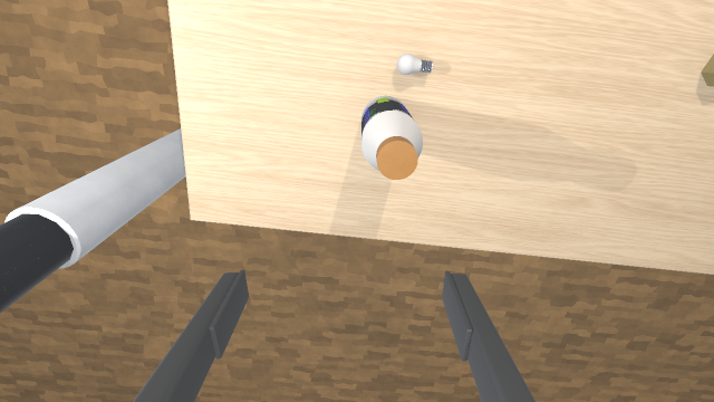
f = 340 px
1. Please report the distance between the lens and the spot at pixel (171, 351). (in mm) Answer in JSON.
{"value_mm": 75}
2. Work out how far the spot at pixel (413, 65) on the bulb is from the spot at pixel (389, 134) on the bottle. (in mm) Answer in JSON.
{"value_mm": 116}
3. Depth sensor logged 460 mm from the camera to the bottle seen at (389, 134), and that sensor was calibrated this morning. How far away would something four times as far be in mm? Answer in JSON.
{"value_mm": 1840}
